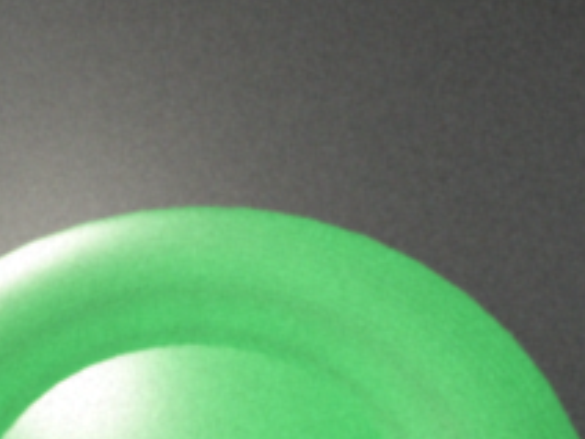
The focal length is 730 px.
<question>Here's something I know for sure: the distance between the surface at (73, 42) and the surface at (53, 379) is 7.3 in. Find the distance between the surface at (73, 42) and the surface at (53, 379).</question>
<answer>7.3 in</answer>
